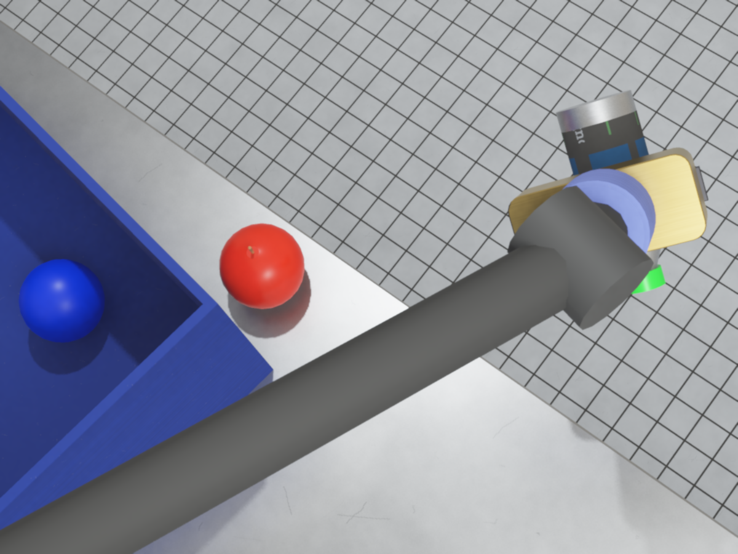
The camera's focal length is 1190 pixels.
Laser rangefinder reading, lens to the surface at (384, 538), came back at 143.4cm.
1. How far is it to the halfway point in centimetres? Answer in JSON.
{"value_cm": 71.7}
